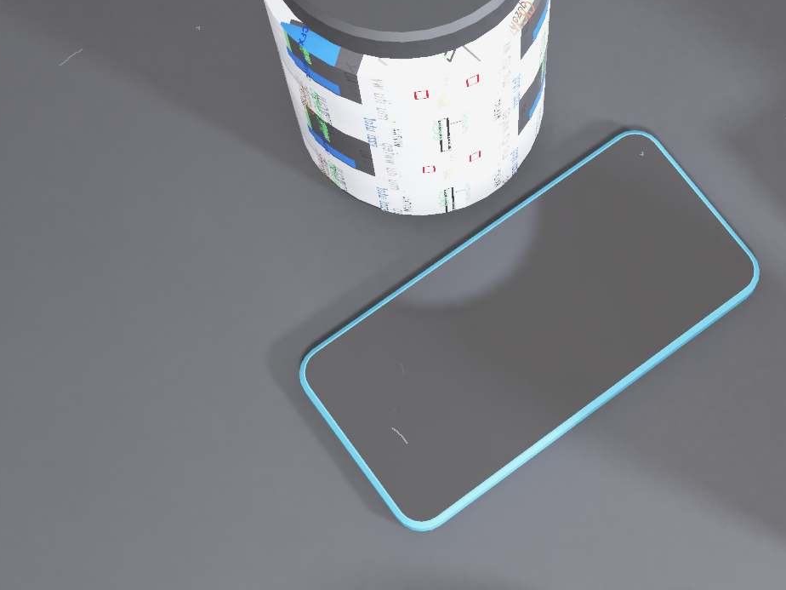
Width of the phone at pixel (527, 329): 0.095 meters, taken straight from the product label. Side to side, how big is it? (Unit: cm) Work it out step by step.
Real span: about 9.5 cm (your figure)
Answer: 9.5 cm
